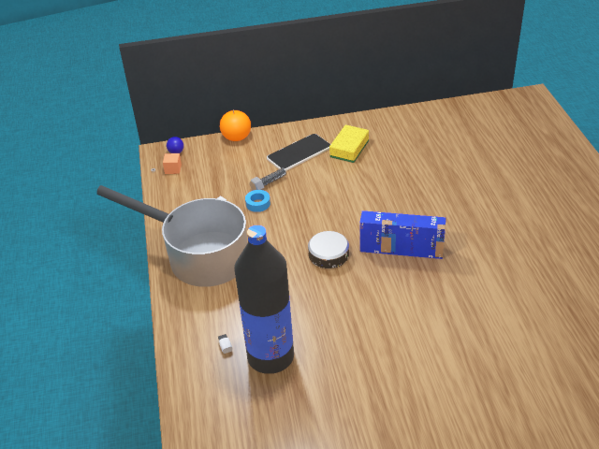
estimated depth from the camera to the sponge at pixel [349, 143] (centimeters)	193
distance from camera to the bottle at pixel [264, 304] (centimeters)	135
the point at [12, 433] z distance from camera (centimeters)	233
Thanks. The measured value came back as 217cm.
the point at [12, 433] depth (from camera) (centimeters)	217
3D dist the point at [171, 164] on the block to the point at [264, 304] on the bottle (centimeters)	62
